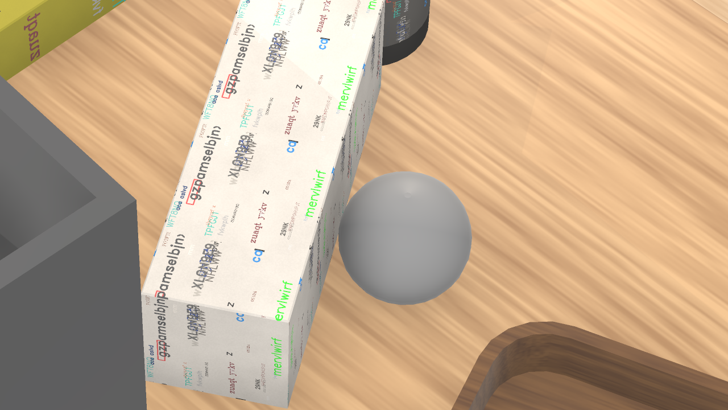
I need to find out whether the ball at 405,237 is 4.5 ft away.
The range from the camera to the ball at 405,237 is 4.6 ft.
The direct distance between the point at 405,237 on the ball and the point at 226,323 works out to 0.3 ft.
